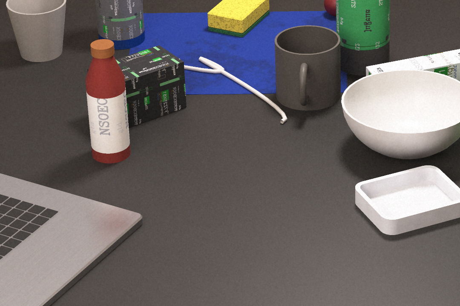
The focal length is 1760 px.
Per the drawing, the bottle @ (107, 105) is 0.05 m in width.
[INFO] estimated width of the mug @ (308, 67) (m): 0.09
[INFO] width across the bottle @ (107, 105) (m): 0.05
